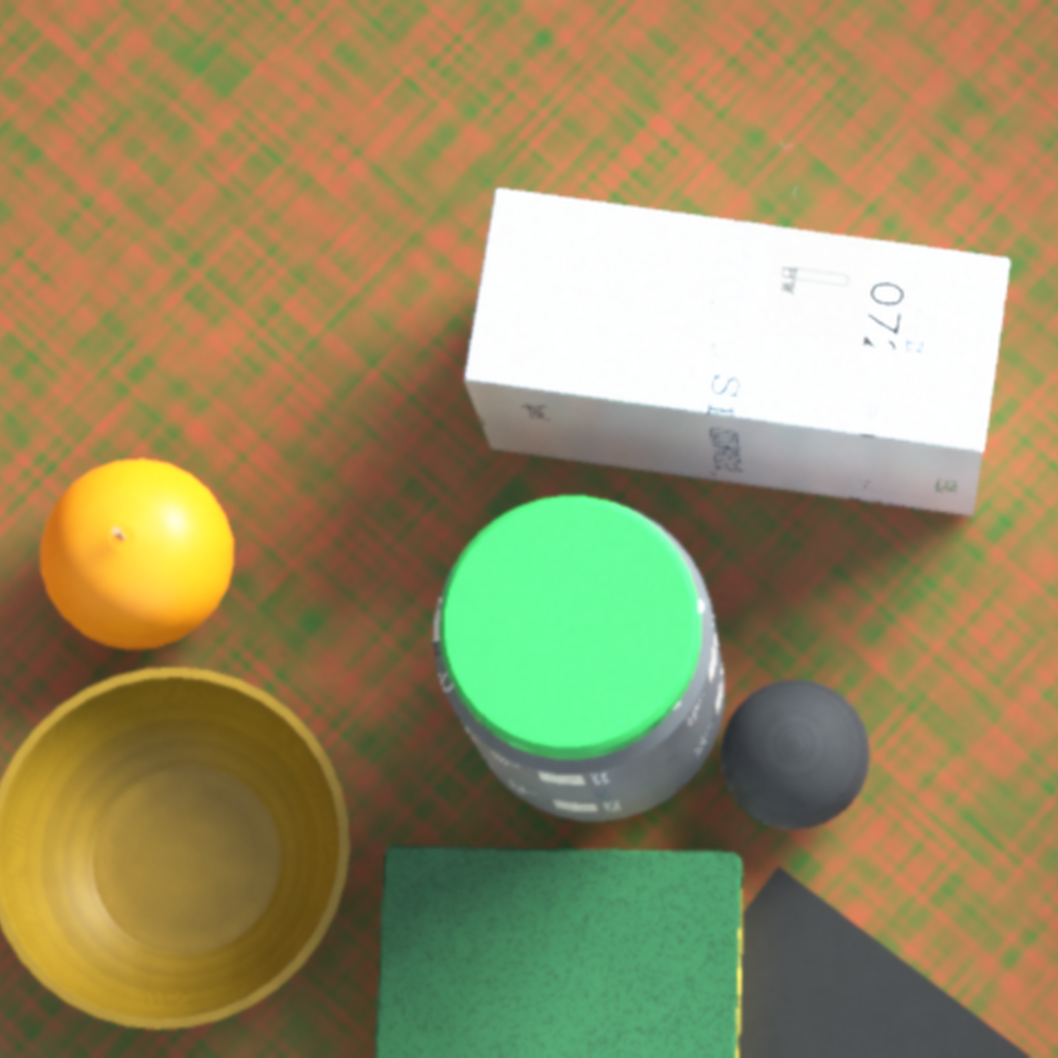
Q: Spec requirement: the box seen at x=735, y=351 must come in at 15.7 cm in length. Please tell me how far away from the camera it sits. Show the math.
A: Actual span: about 16.2 cm
Edge pixels: (475, 316), (991, 387)
Span in the image = sqrt((991 - 475)^2 + (387 - 316)^2) = 521 px
Focal length: about 4020 px
Distance from the camera = focal length * actual span / span in the image = 4020 * 16.2 / 521 = 125.0 cm
